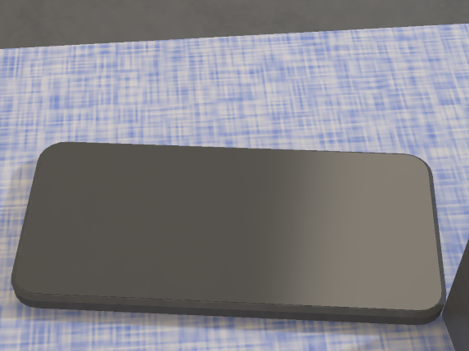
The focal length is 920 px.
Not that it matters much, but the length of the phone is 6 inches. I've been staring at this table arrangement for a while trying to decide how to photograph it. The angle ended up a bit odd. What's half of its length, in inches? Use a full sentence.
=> It works out to 3 inches.
